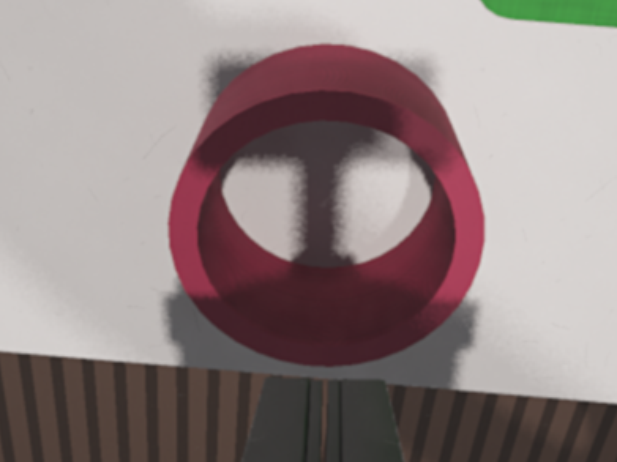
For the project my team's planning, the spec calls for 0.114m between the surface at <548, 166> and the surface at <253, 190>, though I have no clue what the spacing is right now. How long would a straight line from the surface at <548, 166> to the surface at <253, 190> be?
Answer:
0.104m
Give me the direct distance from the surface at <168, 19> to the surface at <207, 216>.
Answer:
0.063m
